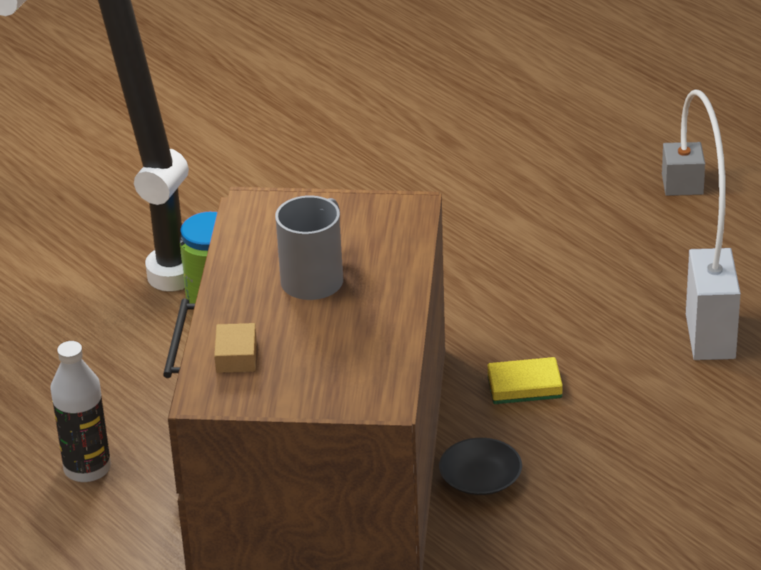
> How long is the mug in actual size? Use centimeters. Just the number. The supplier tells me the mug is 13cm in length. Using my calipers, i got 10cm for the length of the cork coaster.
13
